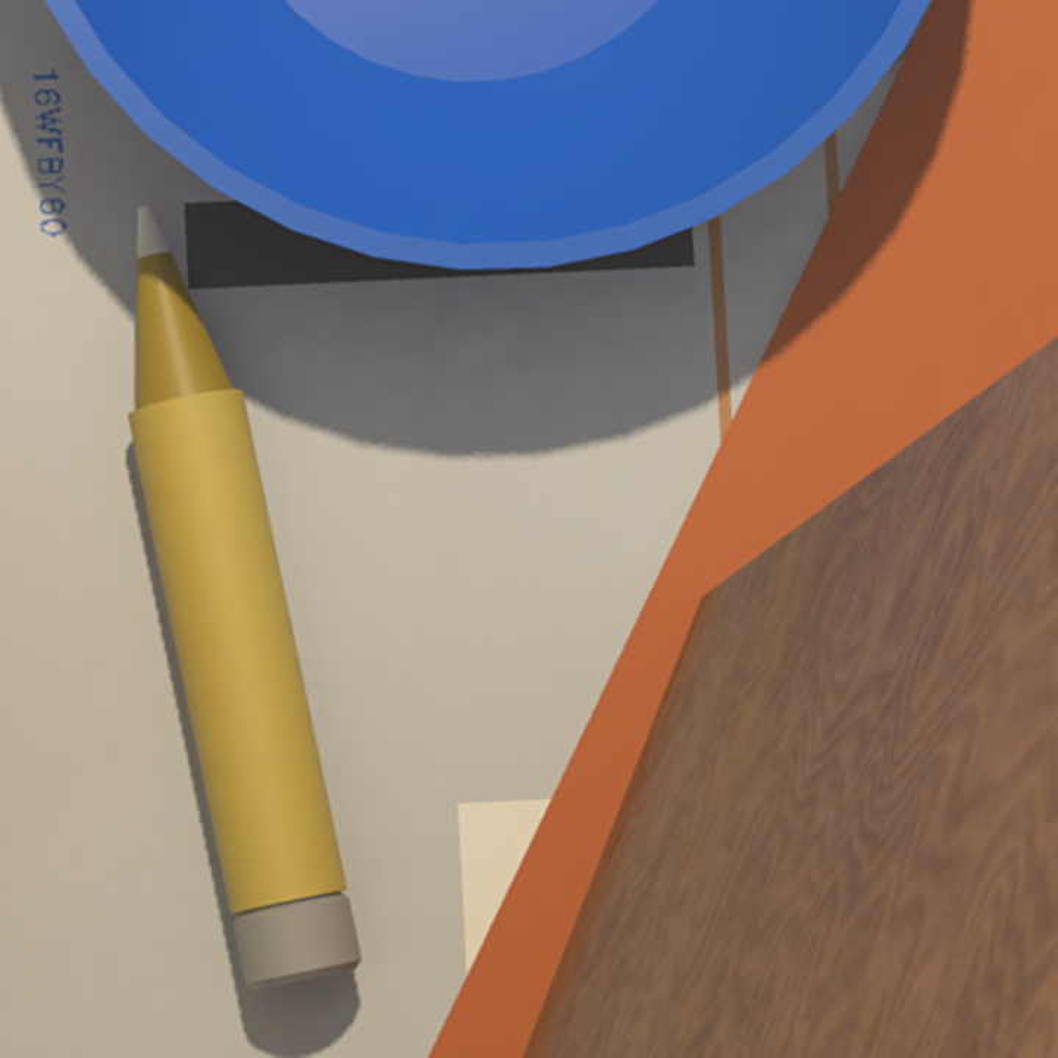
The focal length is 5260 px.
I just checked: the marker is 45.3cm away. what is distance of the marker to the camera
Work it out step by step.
Depth = 45.3 cm (from the question)
Answer: 45.3 cm
